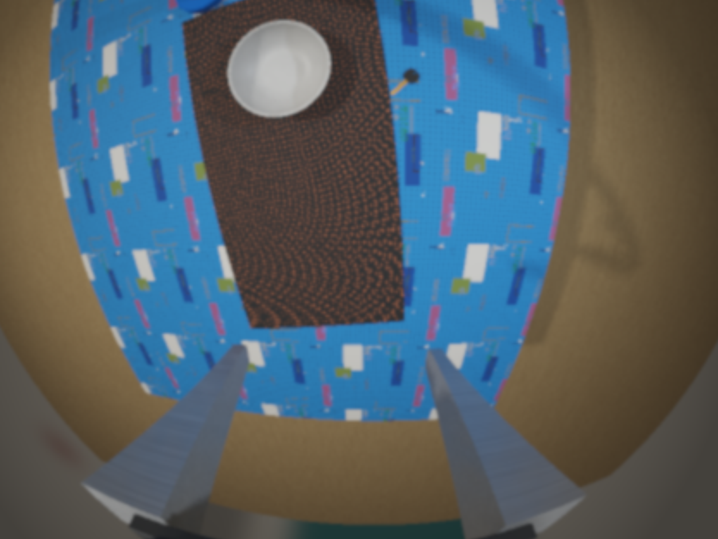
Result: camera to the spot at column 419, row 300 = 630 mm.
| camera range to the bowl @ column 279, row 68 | 419 mm |
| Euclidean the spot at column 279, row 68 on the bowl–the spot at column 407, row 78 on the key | 219 mm |
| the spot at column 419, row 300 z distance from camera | 630 mm |
